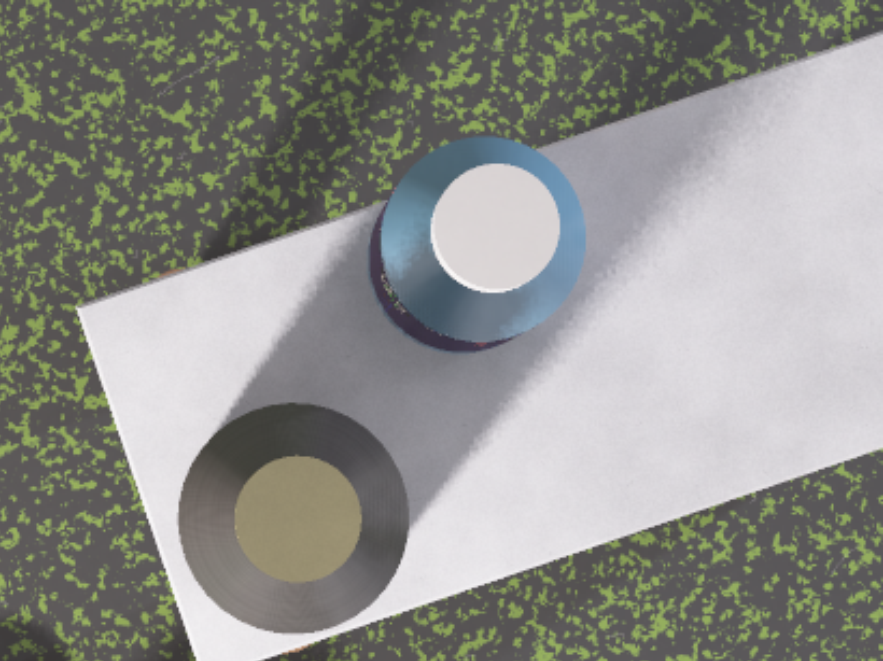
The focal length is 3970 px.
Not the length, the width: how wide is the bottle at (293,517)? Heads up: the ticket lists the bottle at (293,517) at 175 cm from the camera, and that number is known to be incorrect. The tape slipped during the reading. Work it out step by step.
Distance from the camera ~ 97.8 cm
Endpoints: (179, 518), (408, 518)
Size in the image = 408 - 179 = 229 px
Physical size = distance from the camera * size in the image / focal length = 97.8 * 229 / 3970 = 5.6 cm
